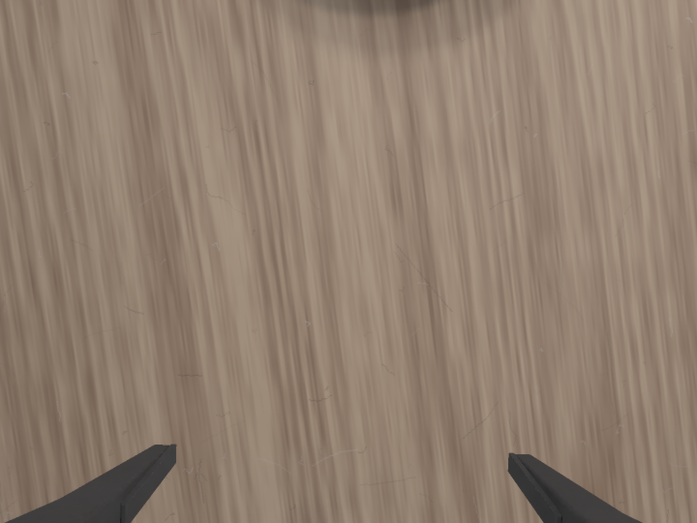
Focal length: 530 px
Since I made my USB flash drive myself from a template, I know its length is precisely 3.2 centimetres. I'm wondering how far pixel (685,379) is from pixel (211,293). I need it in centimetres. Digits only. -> 20.8
